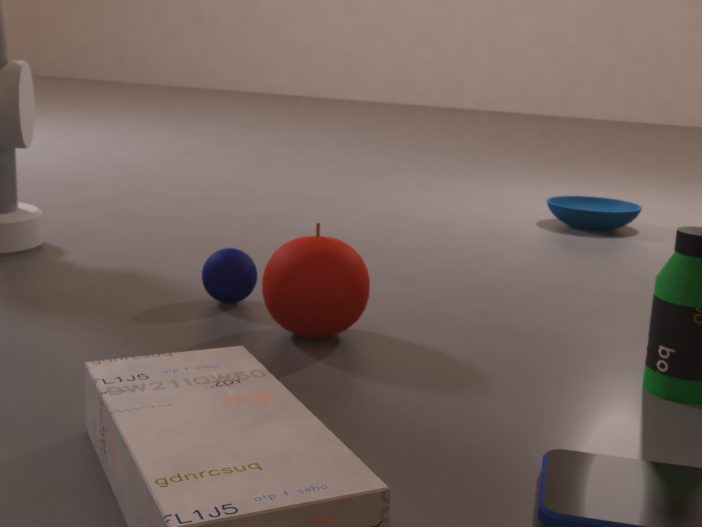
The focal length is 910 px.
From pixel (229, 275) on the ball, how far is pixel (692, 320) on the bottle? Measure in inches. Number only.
13.1
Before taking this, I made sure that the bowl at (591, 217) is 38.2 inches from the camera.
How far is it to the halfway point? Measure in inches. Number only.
19.1
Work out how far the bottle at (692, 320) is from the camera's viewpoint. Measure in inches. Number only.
19.5
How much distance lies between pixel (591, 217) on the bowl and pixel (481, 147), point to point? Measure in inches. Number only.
34
